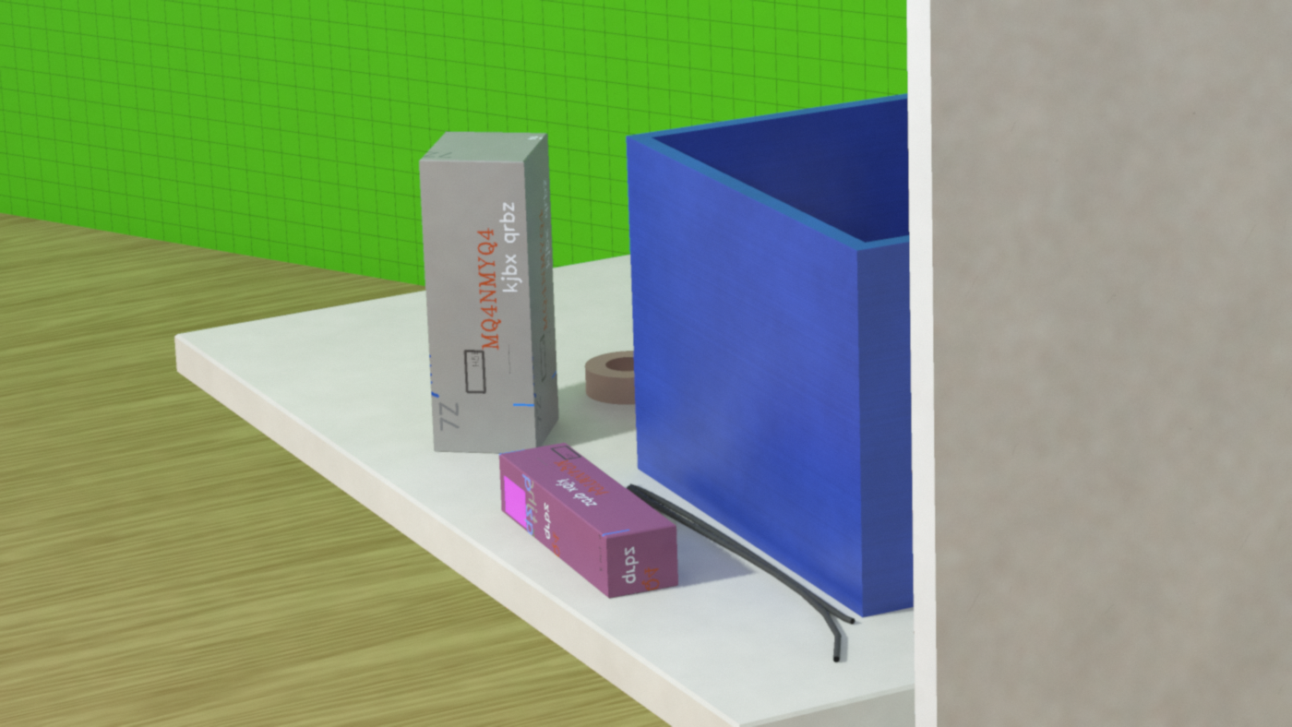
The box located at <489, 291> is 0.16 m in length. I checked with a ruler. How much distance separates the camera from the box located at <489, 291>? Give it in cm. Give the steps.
Real size ≈ 16.0 cm (given)
Edge pixels: (482, 132), (495, 453)
Apparent size = sqrt((495 - 482)^2 + (453 - 132)^2) = 321 px
Focal length ≈ 3950 px
Distance from the camera = focal length * real size / apparent size = 3950 * 16.0 / 321 = 196.9 cm
